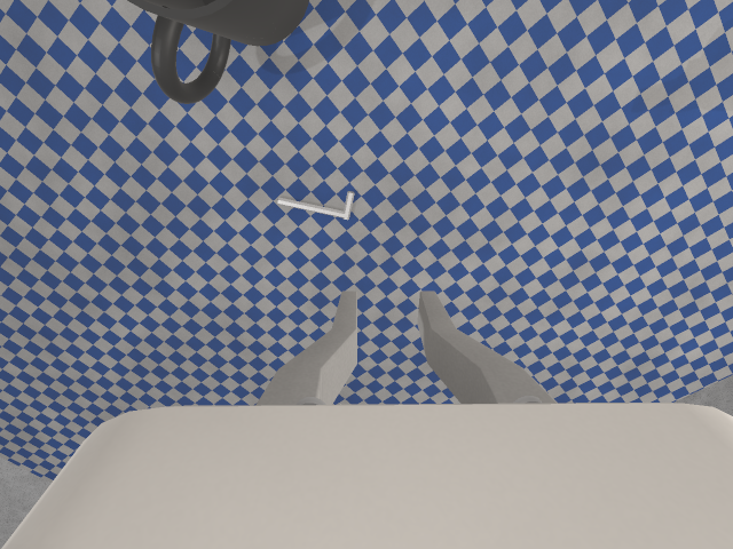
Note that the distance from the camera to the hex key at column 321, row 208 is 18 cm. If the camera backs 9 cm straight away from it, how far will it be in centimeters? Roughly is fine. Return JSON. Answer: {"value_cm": 27}
